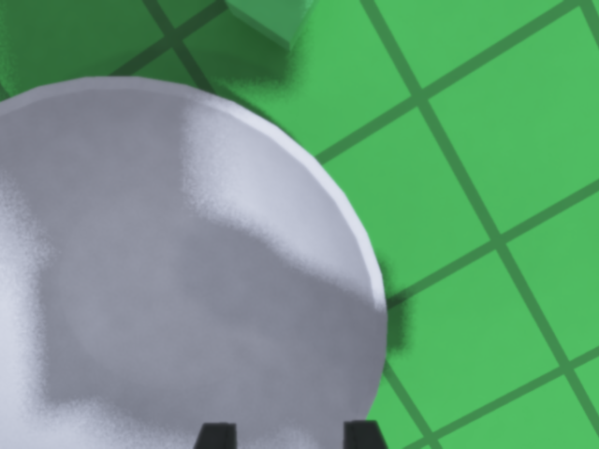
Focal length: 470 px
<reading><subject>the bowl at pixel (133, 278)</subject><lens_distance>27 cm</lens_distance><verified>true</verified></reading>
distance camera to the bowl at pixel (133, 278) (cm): 27
